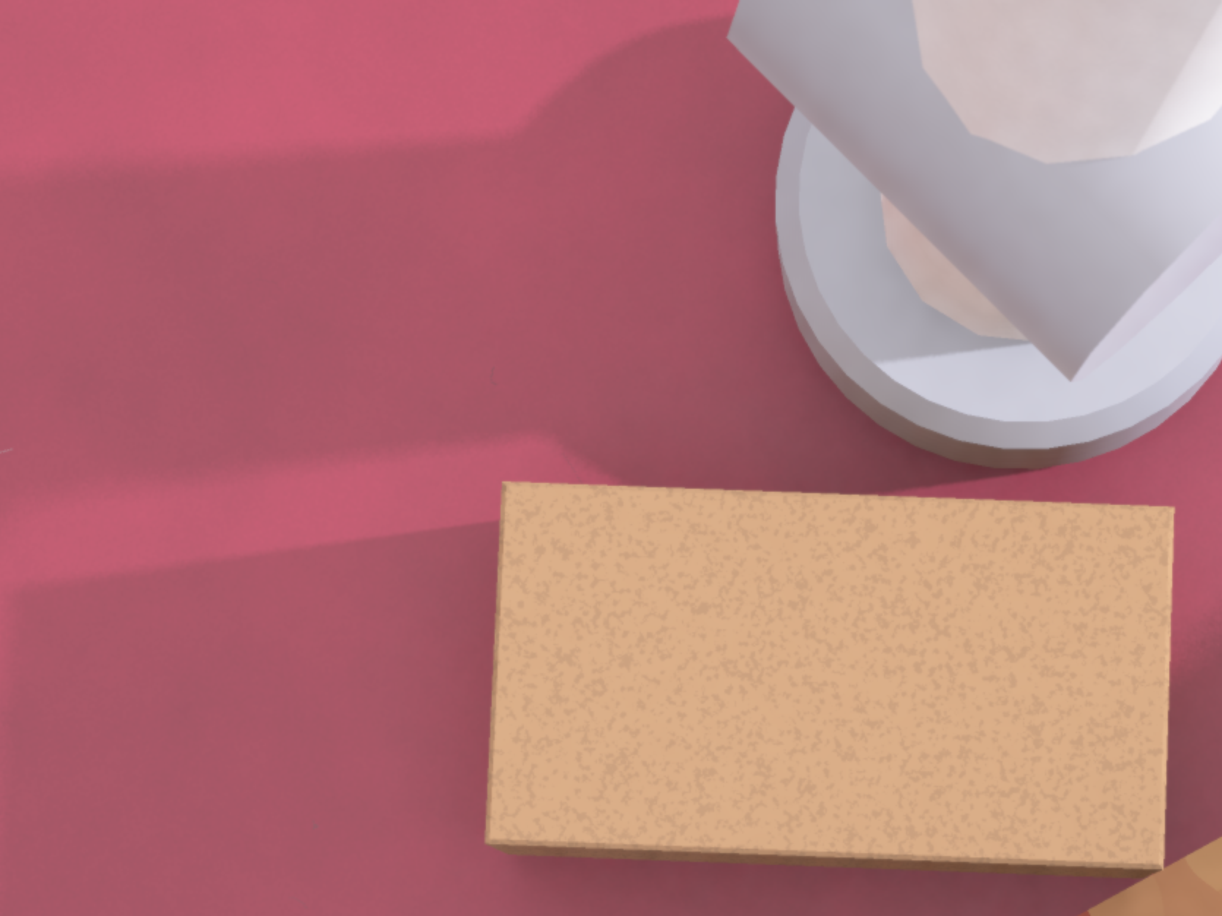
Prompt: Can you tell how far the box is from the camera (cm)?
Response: 69.6 centimetres

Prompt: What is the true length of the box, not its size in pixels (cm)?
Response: 10.9 centimetres

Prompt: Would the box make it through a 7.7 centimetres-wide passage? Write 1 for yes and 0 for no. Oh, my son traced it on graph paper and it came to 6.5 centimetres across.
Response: 1

